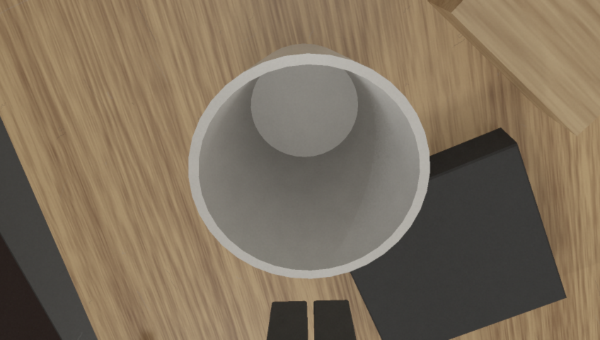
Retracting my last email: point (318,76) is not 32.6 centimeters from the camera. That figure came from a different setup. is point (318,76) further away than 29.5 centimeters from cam no
